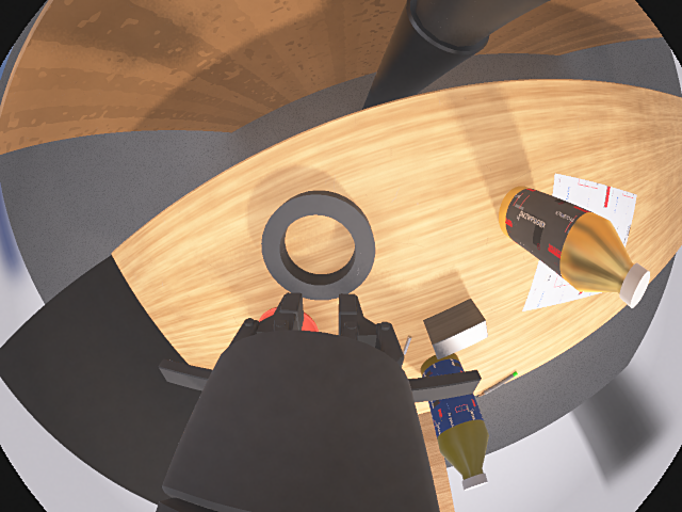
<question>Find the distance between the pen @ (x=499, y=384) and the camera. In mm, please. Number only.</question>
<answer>369</answer>
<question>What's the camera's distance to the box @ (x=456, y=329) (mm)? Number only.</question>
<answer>258</answer>
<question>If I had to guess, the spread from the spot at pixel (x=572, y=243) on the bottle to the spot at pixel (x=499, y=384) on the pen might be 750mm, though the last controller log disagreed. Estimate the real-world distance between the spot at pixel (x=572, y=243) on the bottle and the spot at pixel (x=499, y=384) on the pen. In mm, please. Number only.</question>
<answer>388</answer>
